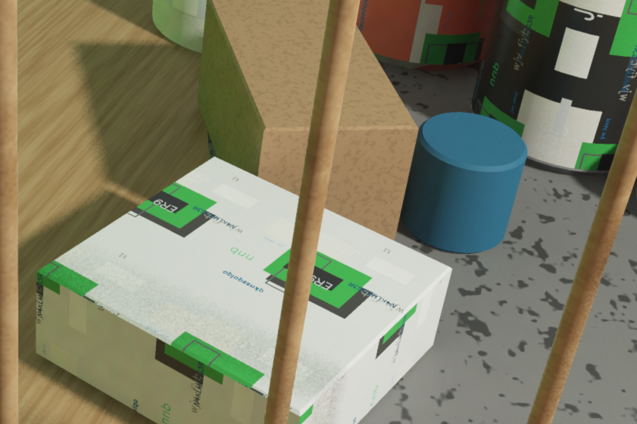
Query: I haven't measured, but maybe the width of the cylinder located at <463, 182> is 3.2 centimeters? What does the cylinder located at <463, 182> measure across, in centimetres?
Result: 3.5 centimeters
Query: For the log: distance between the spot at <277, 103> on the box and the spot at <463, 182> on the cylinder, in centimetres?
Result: 6.4 centimeters
